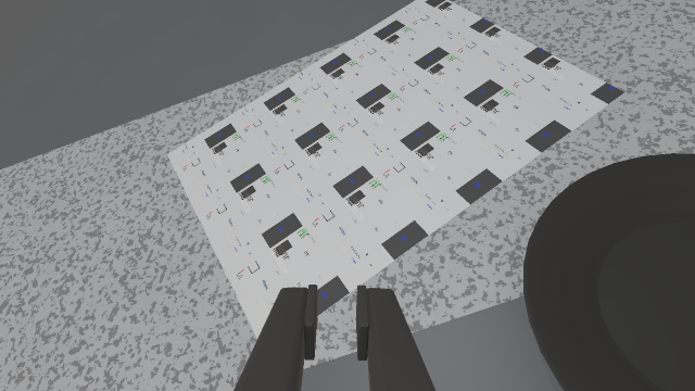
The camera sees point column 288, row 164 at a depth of 32 cm.
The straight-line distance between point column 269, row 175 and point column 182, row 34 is 26 cm.
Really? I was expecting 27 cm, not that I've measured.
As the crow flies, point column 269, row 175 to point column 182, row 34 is 26 cm.
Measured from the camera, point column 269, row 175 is 32 cm away.
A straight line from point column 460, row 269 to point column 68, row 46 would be 56 cm long.
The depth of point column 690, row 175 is 23 cm.
